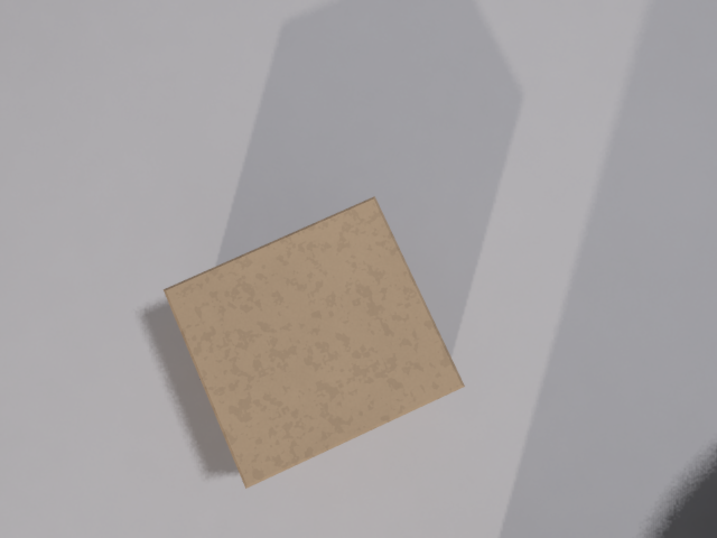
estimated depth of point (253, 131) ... 0.29 m
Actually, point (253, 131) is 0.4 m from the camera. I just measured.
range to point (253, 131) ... 0.4 m
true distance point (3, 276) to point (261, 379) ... 0.17 m
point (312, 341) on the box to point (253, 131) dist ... 0.15 m
